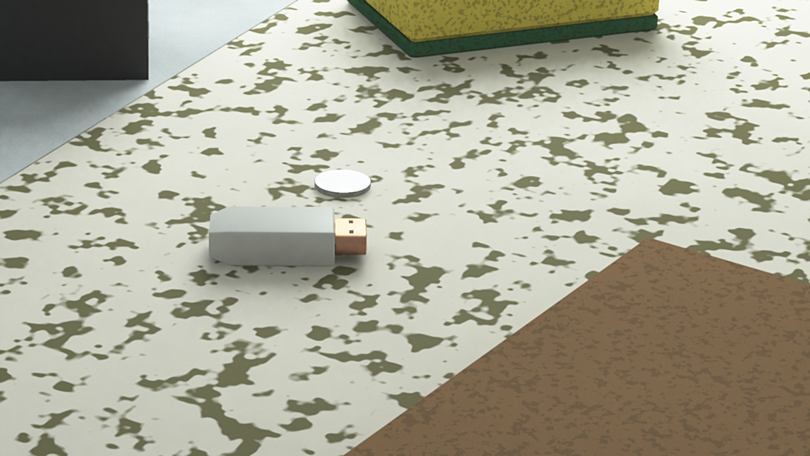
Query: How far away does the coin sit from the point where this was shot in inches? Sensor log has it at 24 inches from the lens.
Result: 24
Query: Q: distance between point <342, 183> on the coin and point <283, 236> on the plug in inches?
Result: 2
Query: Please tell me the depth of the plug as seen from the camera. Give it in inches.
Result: 22.2
